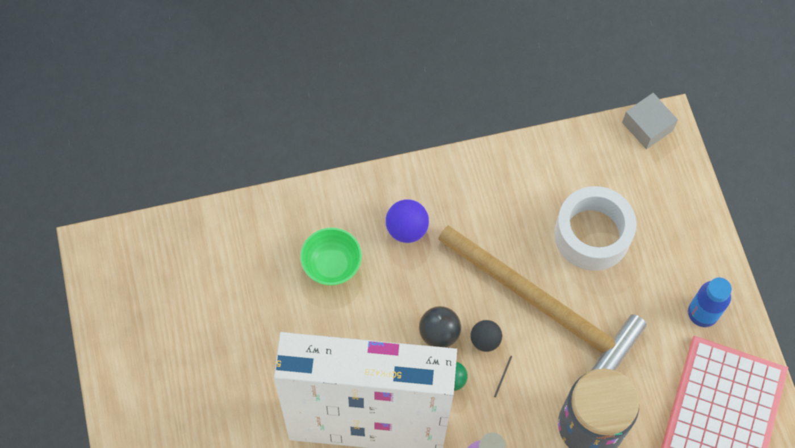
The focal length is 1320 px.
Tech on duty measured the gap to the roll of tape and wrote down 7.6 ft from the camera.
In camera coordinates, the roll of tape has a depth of 7.6 ft.
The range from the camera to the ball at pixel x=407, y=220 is 7.4 ft.
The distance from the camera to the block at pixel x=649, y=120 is 7.8 ft.
